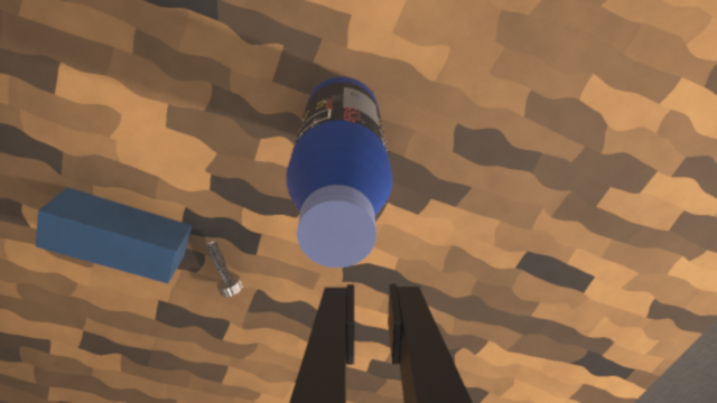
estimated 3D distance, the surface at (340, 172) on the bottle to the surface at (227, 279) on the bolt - 0.211 meters.
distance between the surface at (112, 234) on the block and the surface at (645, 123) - 0.377 meters.
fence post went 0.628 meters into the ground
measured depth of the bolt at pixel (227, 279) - 0.355 meters.
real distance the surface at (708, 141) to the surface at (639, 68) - 0.083 meters.
